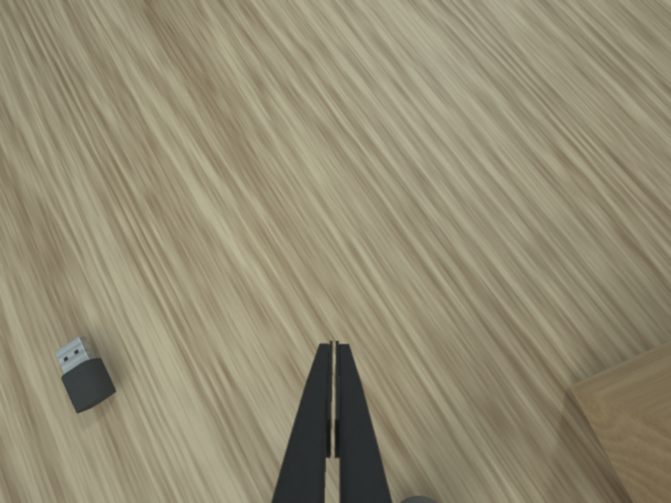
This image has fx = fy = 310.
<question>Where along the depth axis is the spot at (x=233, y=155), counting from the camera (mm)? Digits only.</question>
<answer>161</answer>
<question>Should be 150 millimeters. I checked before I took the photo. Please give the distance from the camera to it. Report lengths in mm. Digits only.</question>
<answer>150</answer>
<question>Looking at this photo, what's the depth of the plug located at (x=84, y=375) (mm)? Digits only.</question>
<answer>123</answer>
